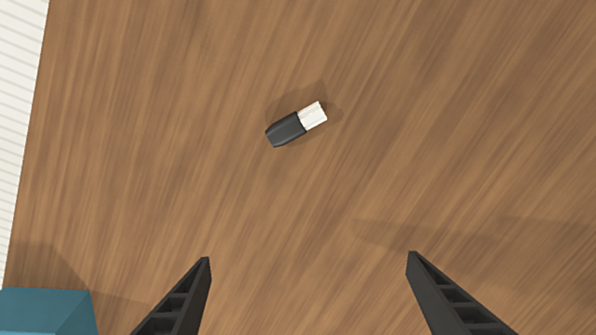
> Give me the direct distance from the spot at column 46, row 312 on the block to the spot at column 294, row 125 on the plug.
Estimated: 9 inches.
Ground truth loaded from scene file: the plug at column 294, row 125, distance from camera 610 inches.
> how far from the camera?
It looks closer to 7.9 inches, so I'd double-check that 610 inches.
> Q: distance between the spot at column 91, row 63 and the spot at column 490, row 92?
That's roughly 9.8 inches.
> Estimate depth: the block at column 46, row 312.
Around 9.3 inches.
